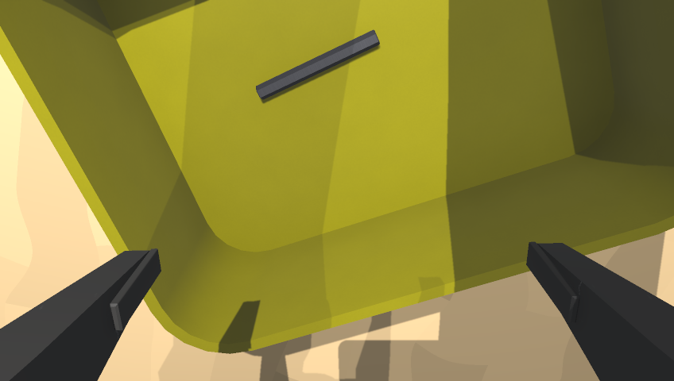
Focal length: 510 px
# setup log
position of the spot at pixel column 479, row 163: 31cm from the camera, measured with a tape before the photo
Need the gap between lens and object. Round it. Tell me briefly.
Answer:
It's 31cm away.
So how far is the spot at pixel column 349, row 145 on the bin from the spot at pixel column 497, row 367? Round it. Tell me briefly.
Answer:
20cm
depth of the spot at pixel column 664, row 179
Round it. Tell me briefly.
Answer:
The depth is 24cm.
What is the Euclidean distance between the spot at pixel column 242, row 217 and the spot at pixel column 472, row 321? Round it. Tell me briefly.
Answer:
It comes to 17cm.
